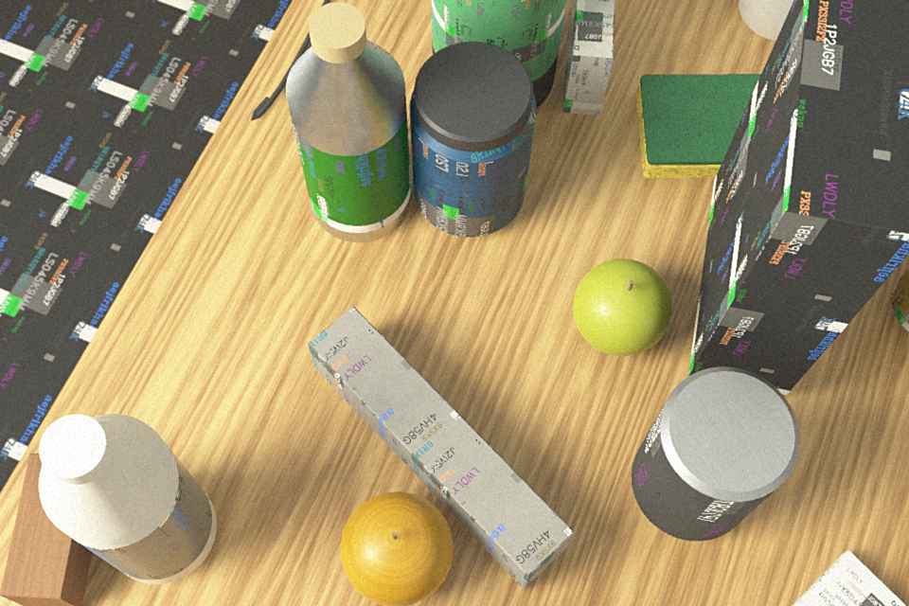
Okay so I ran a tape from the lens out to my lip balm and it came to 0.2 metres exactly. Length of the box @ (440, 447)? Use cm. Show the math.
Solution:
Distance from the camera ≈ 65.9 cm
Endpoints: (324, 330), (550, 562)
Apparent span = √((550 − 324)² + (562 − 330)²) = 324 px
Focal length ≈ 1130 px
True span = distance from the camera × apparent span / focal length = 65.9 × 324 / 1130 = 18.9 cm
